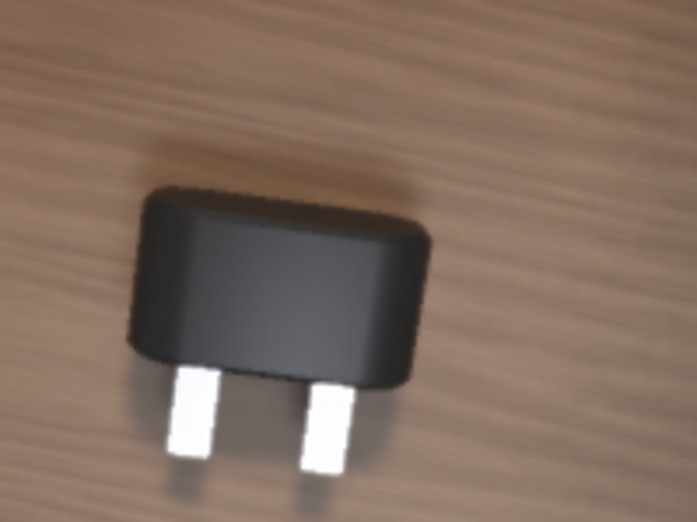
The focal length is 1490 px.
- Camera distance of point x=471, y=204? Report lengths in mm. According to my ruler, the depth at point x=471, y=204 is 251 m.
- 251 m can't be right. It looks like about 251 millimetres.
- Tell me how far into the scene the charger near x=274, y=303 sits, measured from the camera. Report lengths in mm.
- Approximately 227 millimetres.
